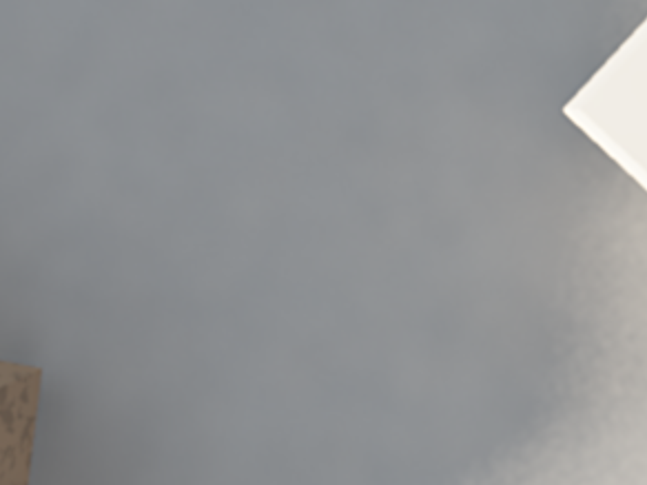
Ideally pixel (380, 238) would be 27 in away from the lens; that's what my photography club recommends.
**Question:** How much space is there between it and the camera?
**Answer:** 7.5 in.

